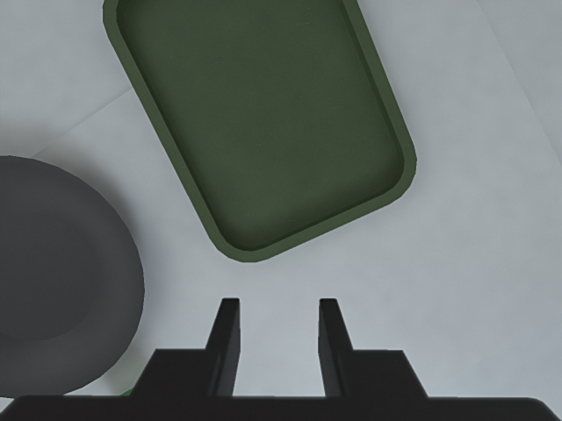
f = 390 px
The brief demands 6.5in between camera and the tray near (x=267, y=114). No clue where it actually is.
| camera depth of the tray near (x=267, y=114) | 9in |
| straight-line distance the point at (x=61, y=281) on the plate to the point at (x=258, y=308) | 4.9in |
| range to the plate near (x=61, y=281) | 9.5in |
